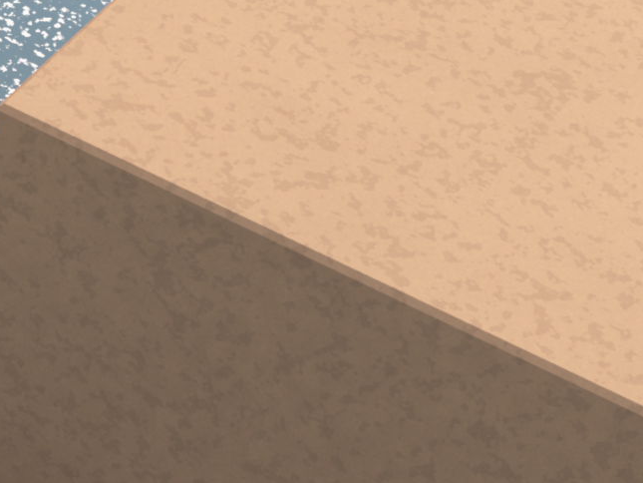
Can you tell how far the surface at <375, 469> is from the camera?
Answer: approx. 0.301 meters
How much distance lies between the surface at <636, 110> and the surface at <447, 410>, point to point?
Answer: approx. 0.062 meters
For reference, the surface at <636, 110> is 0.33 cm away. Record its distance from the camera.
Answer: About 0.331 meters, going by the photo. Is 0.33 cm a typo?
